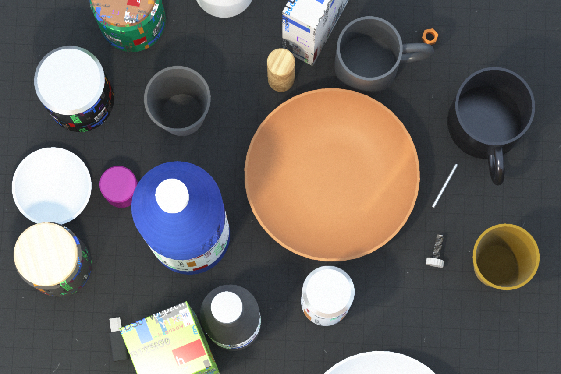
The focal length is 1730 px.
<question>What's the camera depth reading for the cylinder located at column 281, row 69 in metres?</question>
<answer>It's about 1.83 metres away.</answer>
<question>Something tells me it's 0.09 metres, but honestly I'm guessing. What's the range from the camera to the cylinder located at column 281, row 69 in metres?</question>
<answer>Maybe 1.83 metres.</answer>
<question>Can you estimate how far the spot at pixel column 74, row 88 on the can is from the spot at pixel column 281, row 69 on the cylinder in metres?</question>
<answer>Roughly 0.22 metres in a straight line.</answer>
